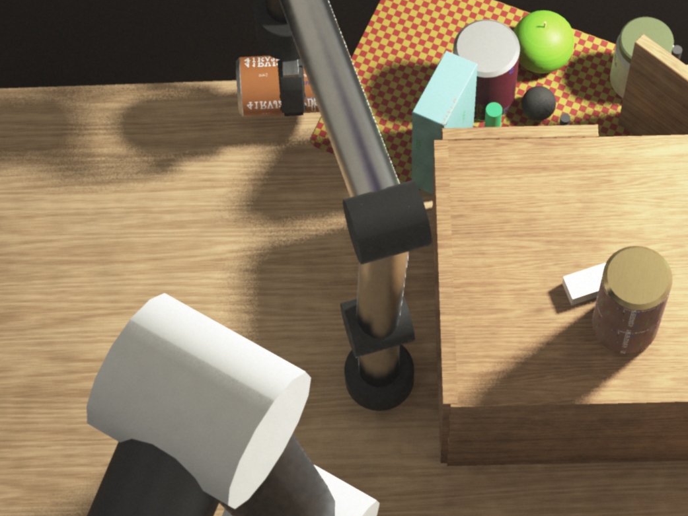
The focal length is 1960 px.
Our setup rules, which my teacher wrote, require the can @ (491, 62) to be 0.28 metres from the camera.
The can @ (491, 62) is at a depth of 2.17 metres.
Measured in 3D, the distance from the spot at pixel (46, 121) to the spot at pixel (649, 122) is 0.69 metres.
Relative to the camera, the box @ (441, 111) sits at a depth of 2.07 metres.
